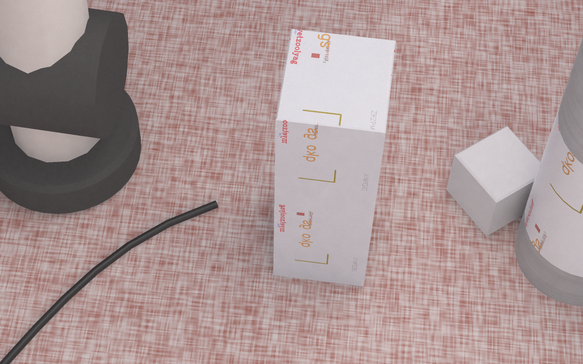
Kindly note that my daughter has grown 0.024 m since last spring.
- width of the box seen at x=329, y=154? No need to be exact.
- around 0.06 m
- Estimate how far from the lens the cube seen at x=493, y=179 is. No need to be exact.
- around 0.86 m
